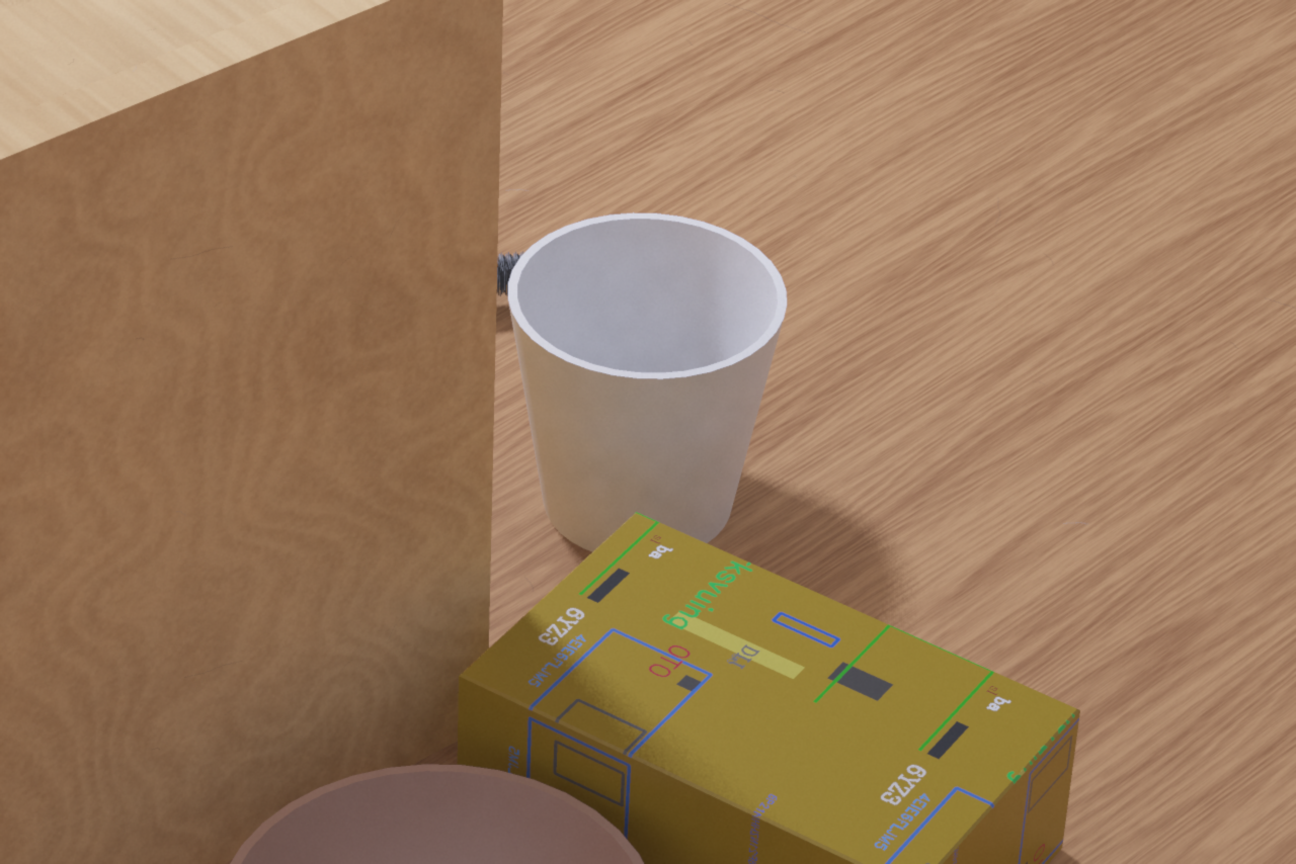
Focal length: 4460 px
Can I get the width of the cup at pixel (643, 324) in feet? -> 0.3 ft, roughly.
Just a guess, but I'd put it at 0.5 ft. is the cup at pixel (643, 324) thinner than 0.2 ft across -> no
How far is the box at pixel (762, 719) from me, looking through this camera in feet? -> It's roughly 4.4 ft from the lens.
